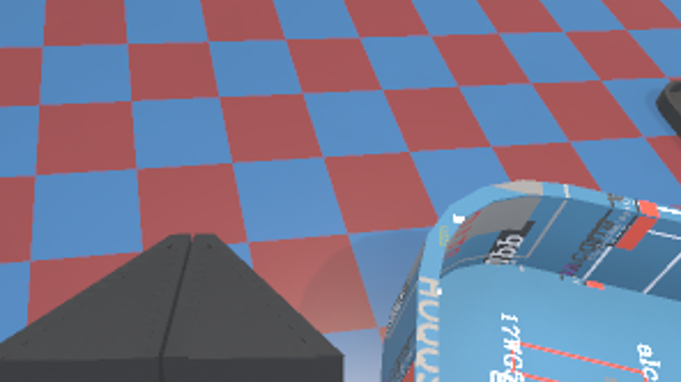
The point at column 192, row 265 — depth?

11.7 cm

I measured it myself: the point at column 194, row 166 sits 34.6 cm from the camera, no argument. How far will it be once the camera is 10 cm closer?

24.6 cm

